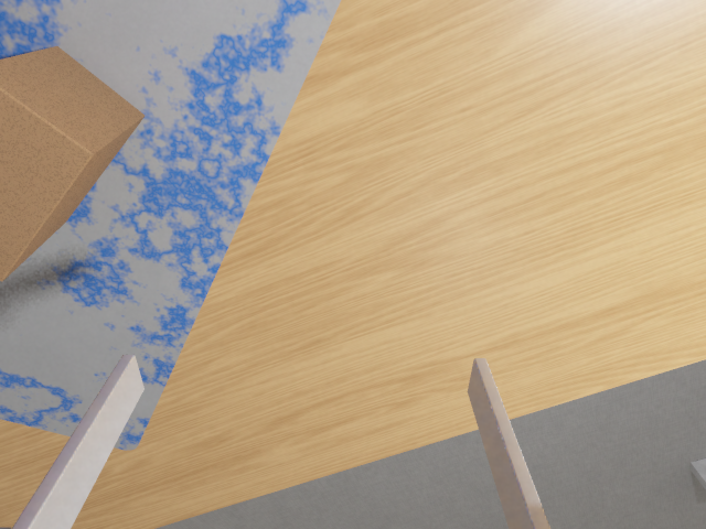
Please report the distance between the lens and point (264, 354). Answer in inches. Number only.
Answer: 13.9
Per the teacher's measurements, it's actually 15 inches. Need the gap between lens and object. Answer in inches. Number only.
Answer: 15
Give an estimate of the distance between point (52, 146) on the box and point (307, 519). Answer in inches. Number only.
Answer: 96.7
